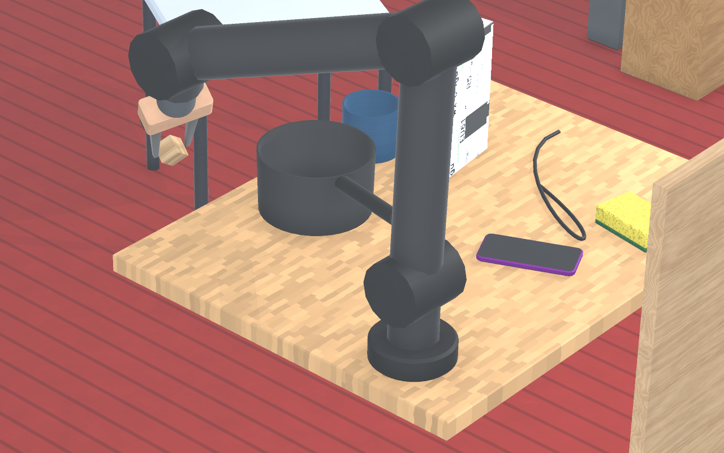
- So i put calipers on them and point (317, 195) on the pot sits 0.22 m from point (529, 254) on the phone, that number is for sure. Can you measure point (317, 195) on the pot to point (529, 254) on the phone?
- 0.22 m
